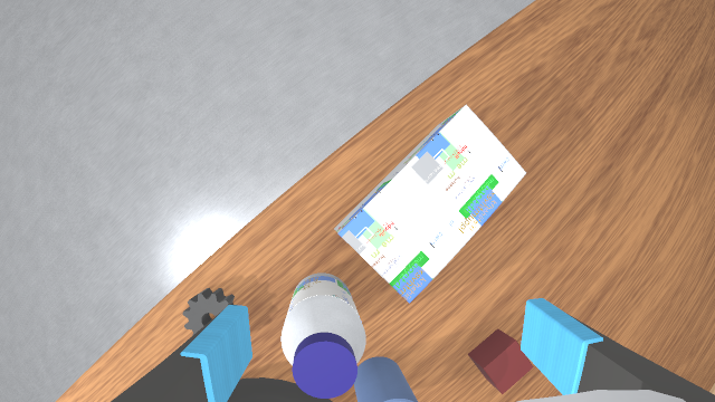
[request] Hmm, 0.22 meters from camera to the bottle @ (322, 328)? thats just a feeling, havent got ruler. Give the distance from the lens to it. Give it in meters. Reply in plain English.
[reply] The z-distance from the camera to the bottle @ (322, 328) is 0.173 meters.
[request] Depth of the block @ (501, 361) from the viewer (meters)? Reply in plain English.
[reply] The depth at the block @ (501, 361) is 0.265 meters.
